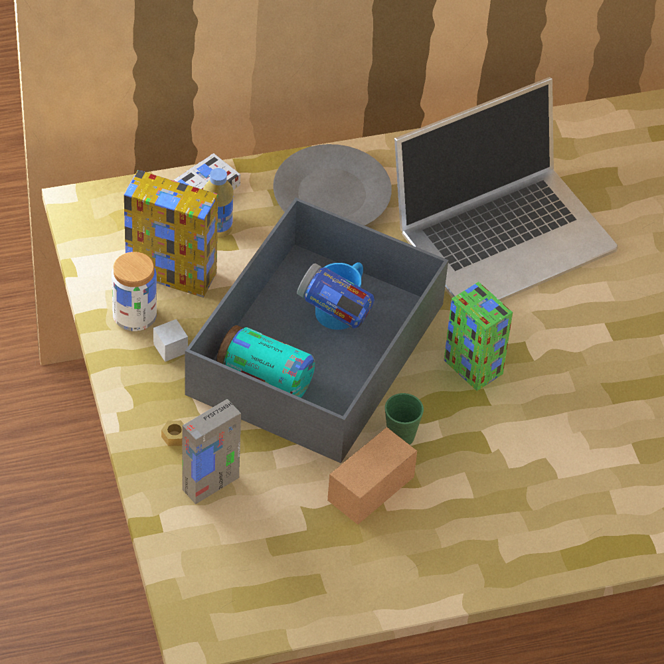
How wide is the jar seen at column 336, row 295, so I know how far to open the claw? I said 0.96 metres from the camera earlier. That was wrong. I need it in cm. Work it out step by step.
Distance from the camera ~ 428.1 cm
Endpoints: (325, 312), (345, 279)
Span in the image = sqrt((345 - 325)**2 + (312 - 279)**2) = 39 px
Focal length ~ 2510 px
True span = distance from the camera * span in the image / focal length = 428.1 * 39 / 2510 = 6.7 cm
